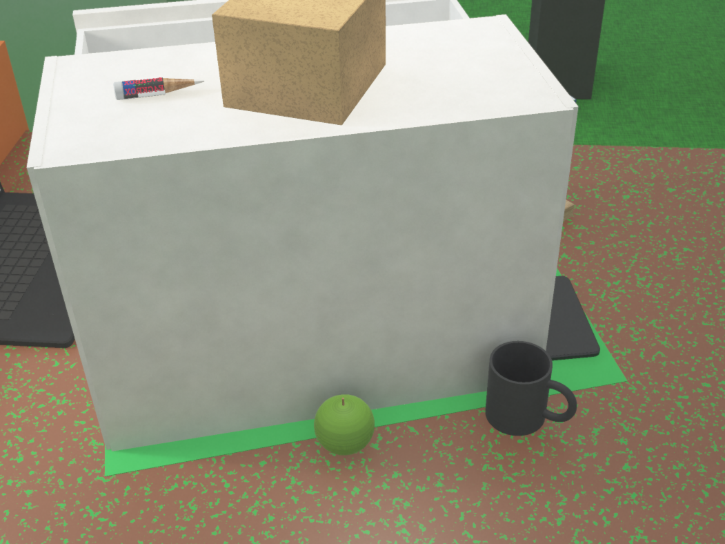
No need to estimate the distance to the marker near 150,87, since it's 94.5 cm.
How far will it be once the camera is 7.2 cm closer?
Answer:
87.3 cm
